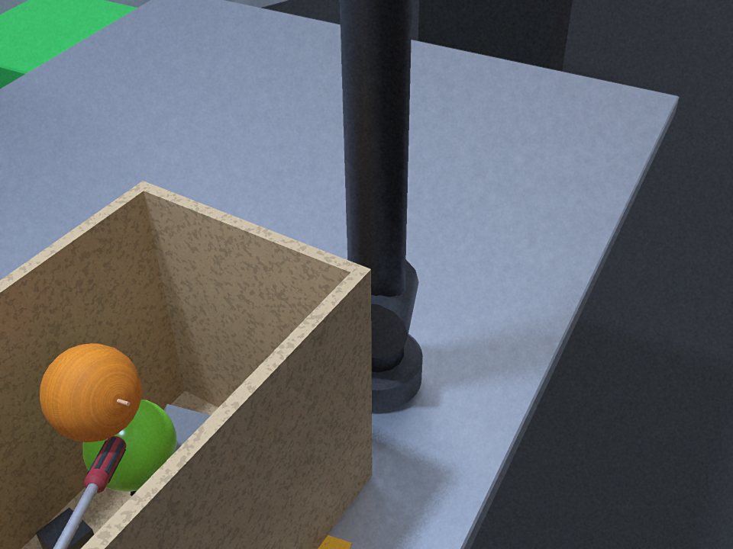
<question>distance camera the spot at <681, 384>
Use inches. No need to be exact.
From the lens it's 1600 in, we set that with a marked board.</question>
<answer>About 76 in, going by the photo. Is 1600 in a typo?</answer>
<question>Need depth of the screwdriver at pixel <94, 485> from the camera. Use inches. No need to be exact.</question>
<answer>~21 in</answer>
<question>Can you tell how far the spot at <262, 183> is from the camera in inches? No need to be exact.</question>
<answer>~41 in</answer>
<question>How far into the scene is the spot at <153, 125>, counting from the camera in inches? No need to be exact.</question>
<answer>~45 in</answer>
